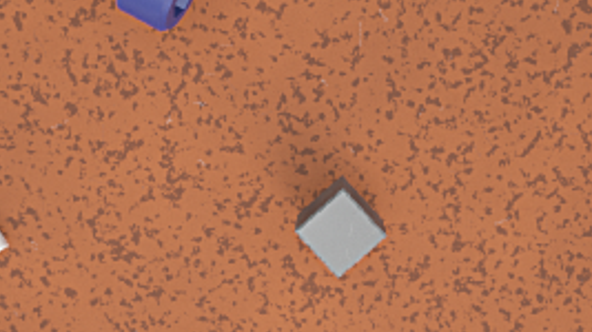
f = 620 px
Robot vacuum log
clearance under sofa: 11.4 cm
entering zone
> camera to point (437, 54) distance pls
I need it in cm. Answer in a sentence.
I'd say 24.2 cm.
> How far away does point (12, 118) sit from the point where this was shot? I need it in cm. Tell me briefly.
Estimated at 25.7 cm.
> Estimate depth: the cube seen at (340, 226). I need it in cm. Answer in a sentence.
It's about 23.2 cm away.
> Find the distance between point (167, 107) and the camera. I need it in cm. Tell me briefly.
About 25.2 cm.
